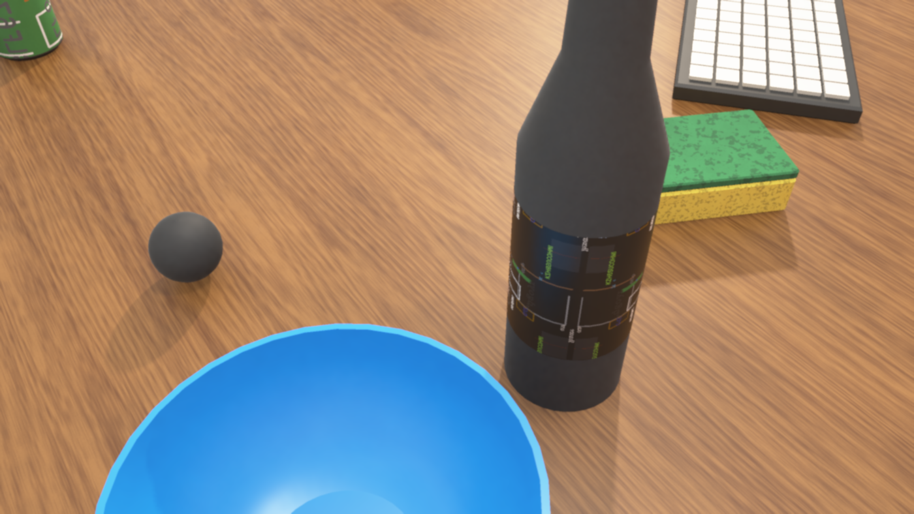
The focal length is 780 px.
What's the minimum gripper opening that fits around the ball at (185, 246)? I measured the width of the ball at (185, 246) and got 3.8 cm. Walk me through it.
Real size ≈ 3.8 cm (from the question)
So the width is 3.8 cm.
